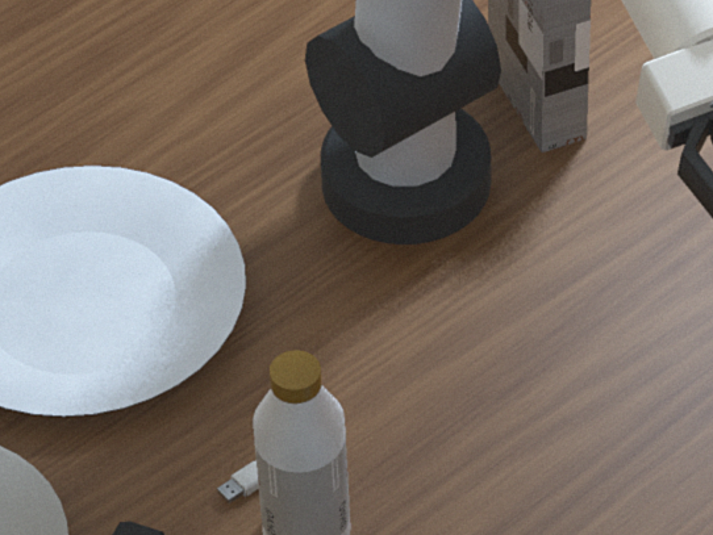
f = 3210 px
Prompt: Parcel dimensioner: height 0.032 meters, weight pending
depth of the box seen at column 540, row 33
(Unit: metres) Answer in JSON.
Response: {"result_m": 2.1}

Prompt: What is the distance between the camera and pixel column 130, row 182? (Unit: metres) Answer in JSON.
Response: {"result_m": 2.2}

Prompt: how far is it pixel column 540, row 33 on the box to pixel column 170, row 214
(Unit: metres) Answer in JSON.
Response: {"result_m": 0.3}

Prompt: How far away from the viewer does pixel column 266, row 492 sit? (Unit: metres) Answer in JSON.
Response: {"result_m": 1.9}

